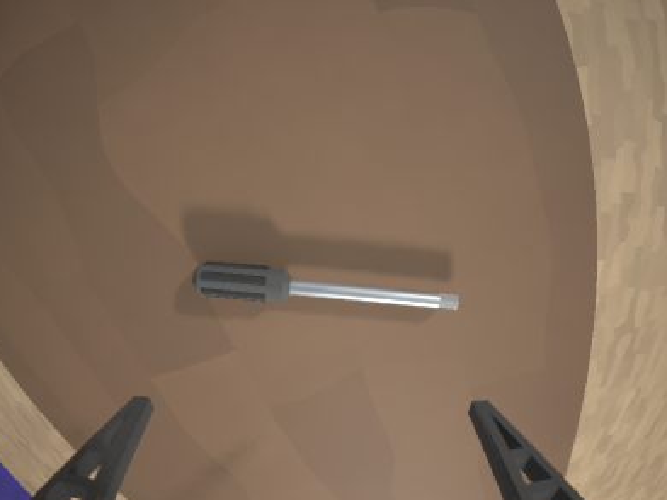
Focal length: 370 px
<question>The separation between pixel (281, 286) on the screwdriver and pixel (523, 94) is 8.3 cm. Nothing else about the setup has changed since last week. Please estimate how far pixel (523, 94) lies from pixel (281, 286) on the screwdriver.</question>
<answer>8.3 cm</answer>
